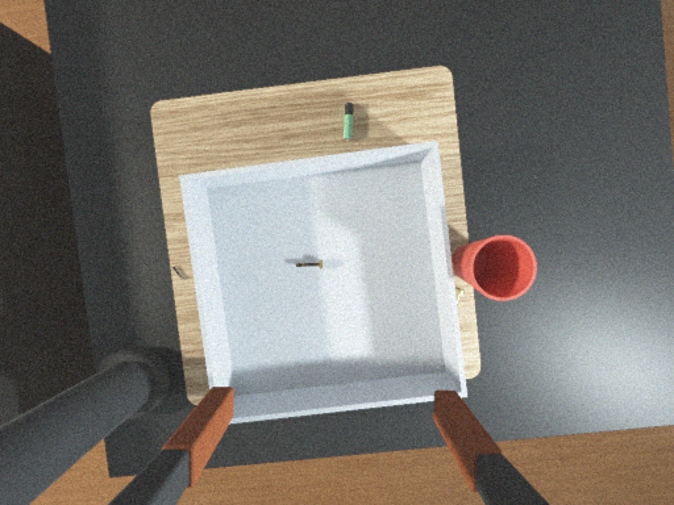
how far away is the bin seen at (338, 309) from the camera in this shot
around 17 inches
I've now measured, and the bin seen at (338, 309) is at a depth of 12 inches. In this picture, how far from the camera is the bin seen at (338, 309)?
12 inches
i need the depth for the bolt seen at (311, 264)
around 12 inches
